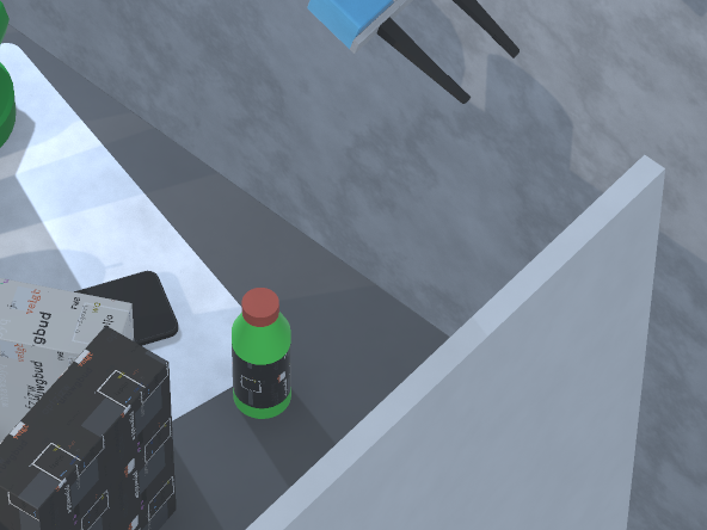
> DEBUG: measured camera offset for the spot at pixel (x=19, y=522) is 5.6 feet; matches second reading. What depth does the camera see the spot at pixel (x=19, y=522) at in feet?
5.6
